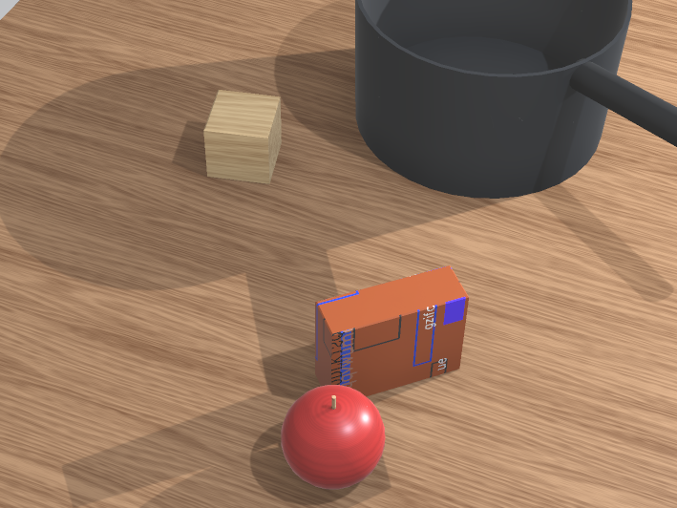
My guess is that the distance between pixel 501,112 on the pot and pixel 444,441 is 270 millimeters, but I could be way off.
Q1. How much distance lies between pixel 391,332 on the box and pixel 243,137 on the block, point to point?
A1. 217 millimeters

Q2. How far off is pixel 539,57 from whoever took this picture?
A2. 1057 millimeters

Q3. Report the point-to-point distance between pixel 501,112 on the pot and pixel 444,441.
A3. 236 millimeters

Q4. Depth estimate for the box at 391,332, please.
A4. 781 millimeters

